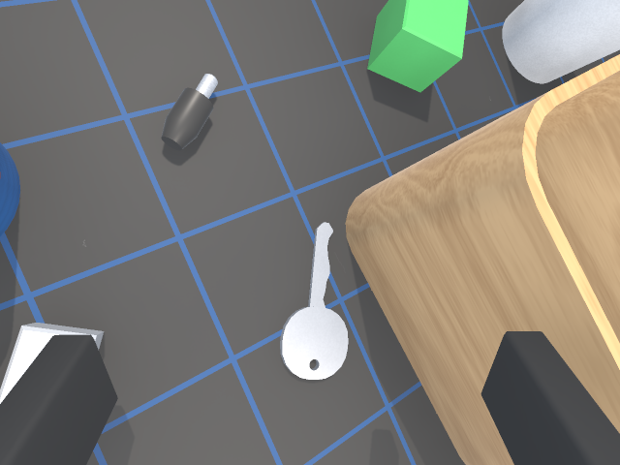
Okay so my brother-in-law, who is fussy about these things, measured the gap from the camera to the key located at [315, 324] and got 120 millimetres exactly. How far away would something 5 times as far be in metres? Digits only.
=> 0.6
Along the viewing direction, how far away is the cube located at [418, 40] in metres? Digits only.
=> 0.127
